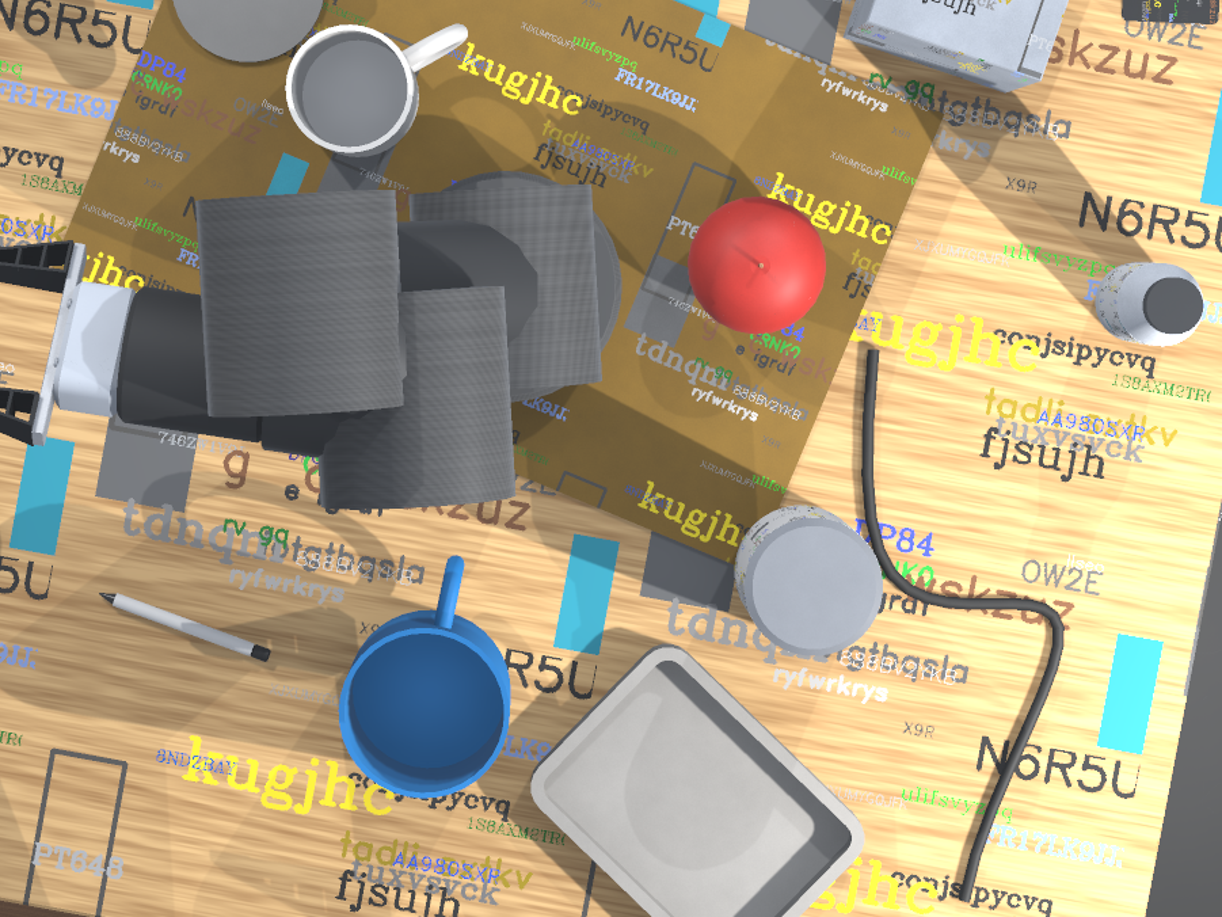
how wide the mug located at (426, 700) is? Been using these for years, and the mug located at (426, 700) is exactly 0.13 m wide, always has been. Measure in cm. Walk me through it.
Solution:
Physical size: about 13.0 cm, as given
No estimate is needed, so the answer is 13.0 cm.
